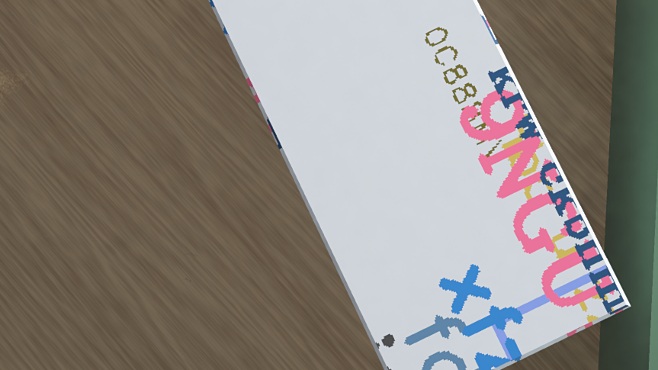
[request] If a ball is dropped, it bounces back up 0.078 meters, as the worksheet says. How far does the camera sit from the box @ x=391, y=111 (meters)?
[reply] 0.301
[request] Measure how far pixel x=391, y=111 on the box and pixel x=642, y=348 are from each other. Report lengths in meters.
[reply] 0.183
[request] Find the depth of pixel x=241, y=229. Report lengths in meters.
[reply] 0.565
